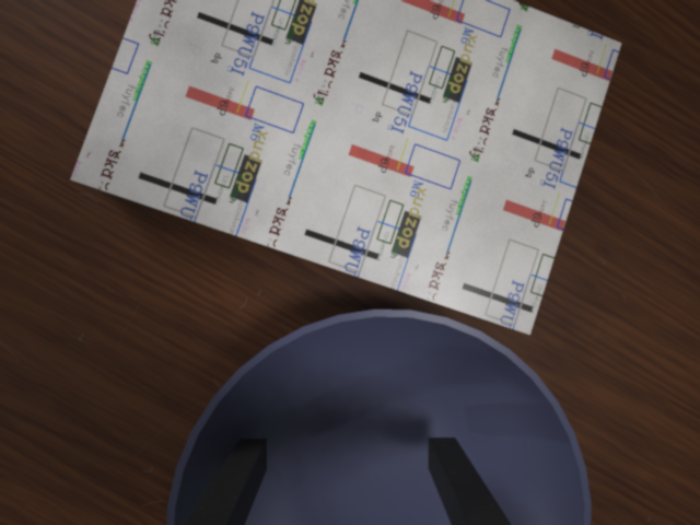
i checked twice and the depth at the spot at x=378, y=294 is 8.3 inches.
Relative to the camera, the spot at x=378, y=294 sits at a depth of 8.3 inches.
